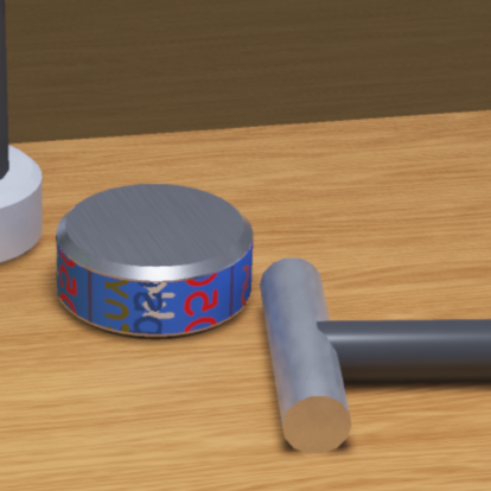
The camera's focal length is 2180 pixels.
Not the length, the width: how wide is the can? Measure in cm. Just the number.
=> 8.3
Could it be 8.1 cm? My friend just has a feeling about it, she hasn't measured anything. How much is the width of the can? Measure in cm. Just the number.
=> 8.3
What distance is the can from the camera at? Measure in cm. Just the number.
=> 91
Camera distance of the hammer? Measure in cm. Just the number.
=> 87.8
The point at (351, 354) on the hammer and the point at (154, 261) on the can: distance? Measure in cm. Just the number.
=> 9.3
